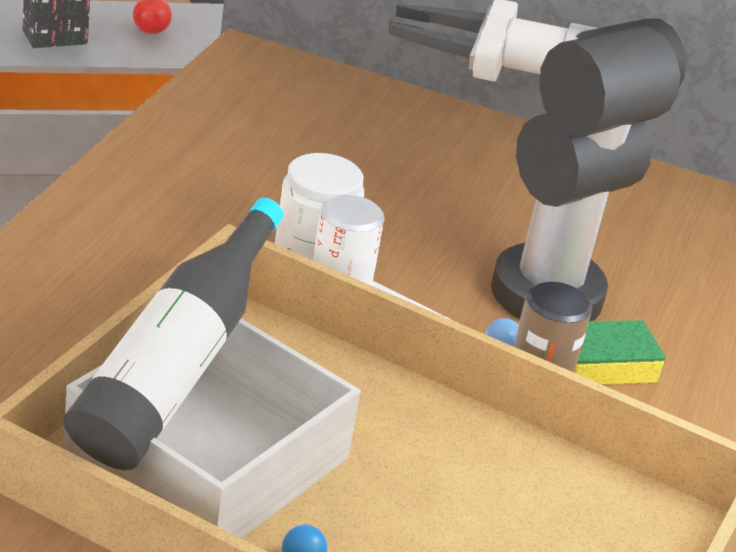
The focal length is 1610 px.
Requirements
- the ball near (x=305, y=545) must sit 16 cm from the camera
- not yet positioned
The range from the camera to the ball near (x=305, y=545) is 138 cm.
